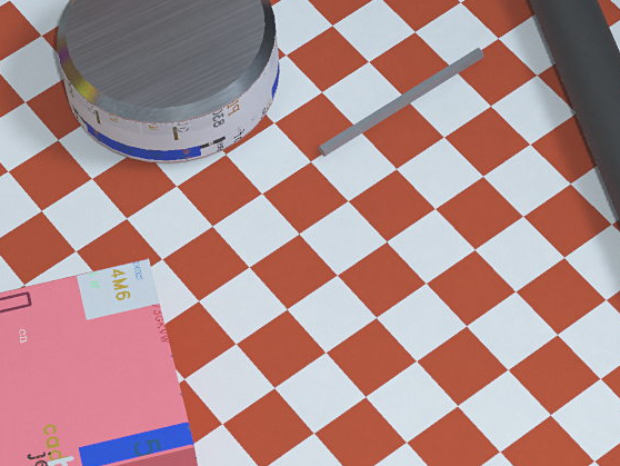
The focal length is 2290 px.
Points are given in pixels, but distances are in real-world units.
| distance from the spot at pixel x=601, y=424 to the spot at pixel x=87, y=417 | 0.18 m |
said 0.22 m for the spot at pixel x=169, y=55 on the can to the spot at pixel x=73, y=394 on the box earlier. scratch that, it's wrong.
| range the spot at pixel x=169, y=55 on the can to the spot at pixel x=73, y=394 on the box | 0.15 m |
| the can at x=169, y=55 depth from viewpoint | 0.87 m |
